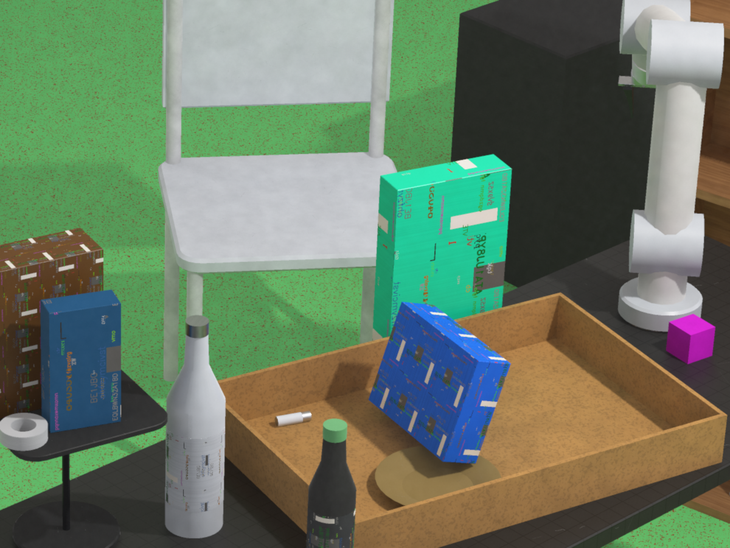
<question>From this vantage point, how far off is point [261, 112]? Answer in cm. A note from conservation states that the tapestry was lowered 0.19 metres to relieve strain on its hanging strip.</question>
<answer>roughly 663 centimetres</answer>
